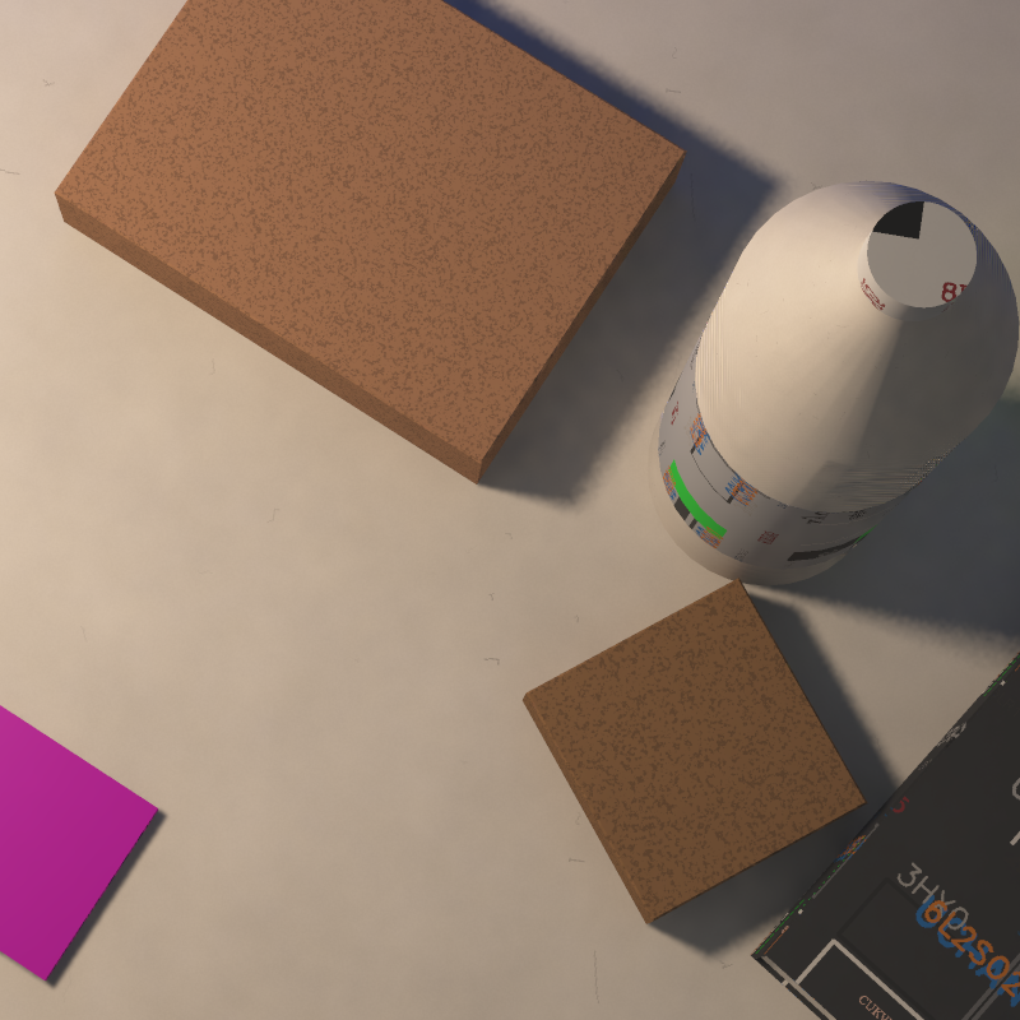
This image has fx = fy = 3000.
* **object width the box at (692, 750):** 9.1 centimeters.
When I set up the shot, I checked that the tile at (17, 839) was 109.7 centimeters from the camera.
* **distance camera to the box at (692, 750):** 108.3 centimeters.
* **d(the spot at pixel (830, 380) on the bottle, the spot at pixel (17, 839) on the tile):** 38.1 centimeters.
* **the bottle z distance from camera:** 86.6 centimeters.
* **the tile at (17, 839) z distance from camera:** 109.7 centimeters.
